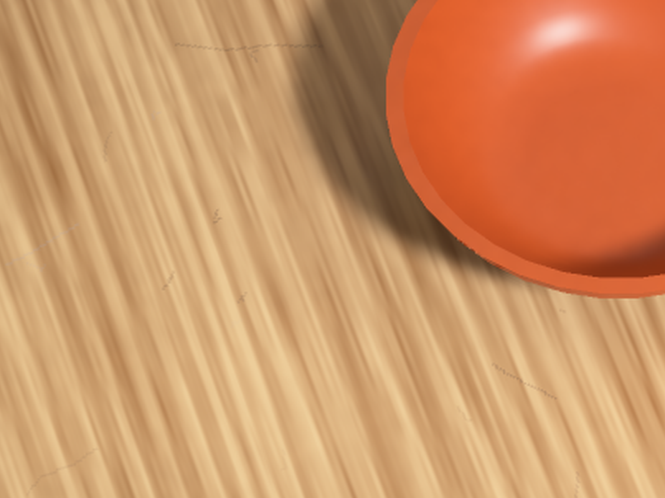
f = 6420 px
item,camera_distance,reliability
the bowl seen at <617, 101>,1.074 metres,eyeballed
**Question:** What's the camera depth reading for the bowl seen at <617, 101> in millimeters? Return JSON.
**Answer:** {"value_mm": 1099}

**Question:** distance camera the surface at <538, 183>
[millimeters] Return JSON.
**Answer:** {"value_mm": 1091}

